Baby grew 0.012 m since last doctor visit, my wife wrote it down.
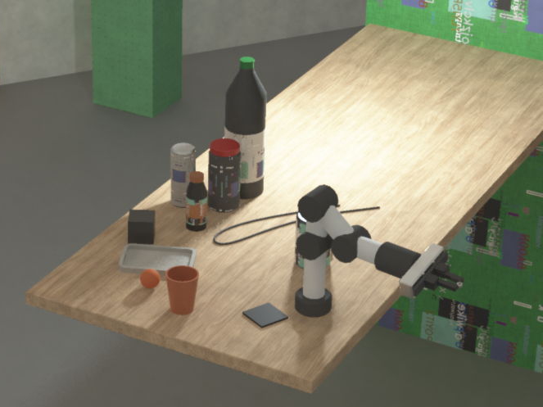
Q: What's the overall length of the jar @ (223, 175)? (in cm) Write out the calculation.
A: Depth ≈ 382.5 cm
Edges: (223, 212), (224, 138)
Span in pixels = √((224 - 223)² + (212 - 138)²) = 74 px
Focal length ≈ 1790 px
Actual span = depth × span in pixels / focal length = 382.5 × 74 / 1790 = 15.8 cm
